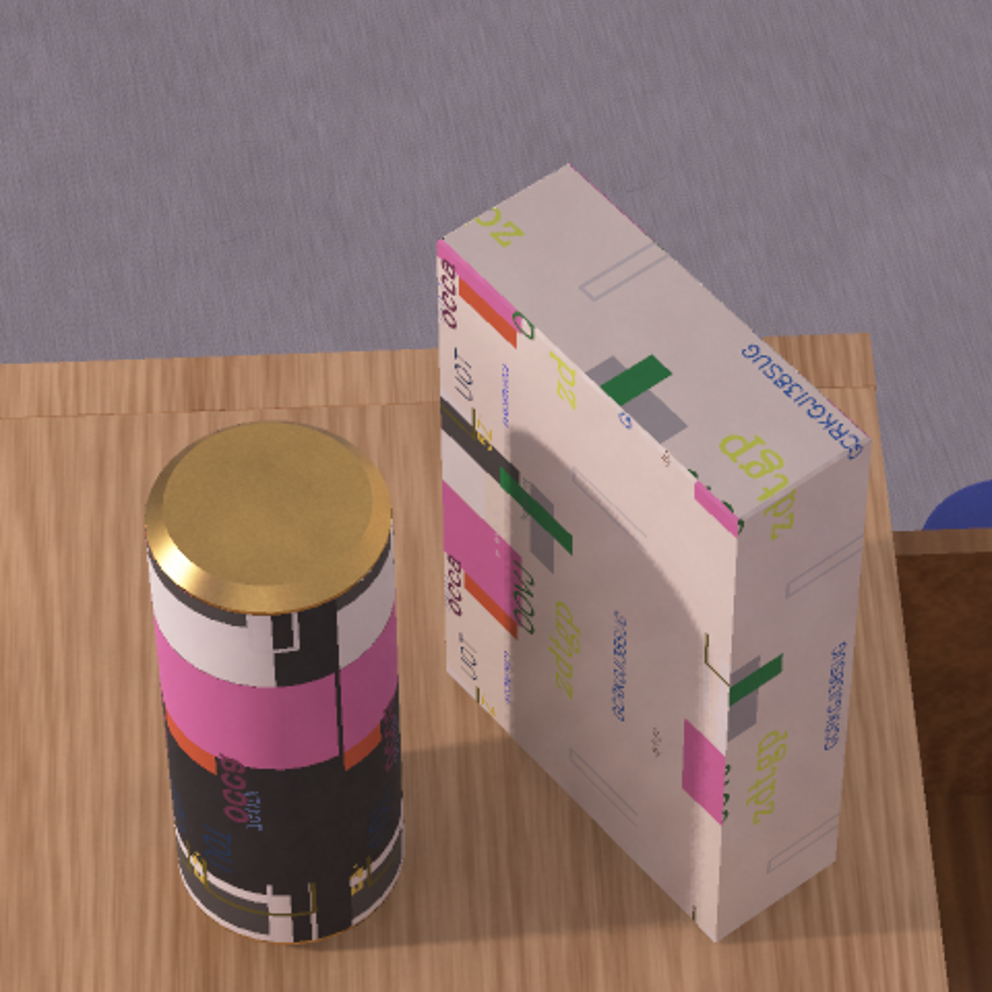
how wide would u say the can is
52 mm.
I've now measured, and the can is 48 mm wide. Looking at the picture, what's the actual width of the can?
48 mm.
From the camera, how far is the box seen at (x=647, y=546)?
962 mm.
